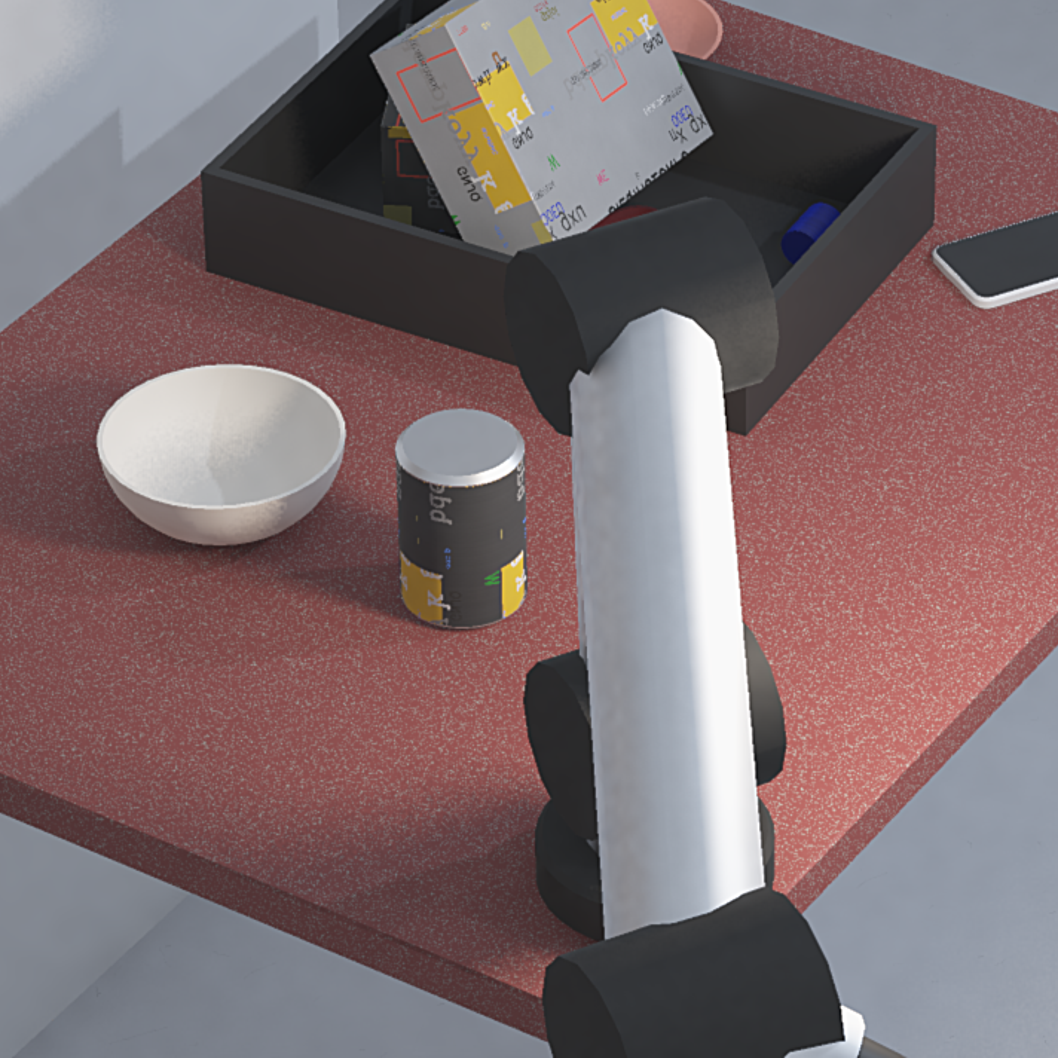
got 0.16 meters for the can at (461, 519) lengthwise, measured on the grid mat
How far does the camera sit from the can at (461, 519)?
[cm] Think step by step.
Real size = 16.0 cm, as given
Opposite edges: (458, 409), (466, 628)
Apparent size = sqrt((466 - 458)**2 + (628 - 409)**2) = 219 px
Focal length ~ 6270 px
Distance = focal length * real size / apparent size = 6270 * 16.0 / 219 = 458.1 cm
